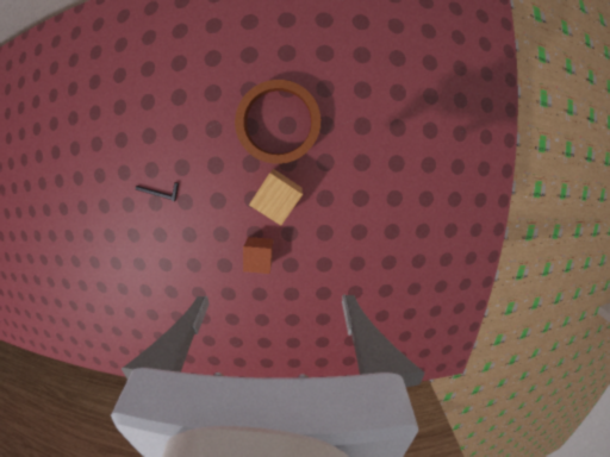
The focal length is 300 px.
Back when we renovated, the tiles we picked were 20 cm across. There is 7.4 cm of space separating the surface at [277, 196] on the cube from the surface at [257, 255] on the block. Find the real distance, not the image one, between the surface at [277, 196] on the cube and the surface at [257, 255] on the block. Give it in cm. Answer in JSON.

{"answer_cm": 7.4}

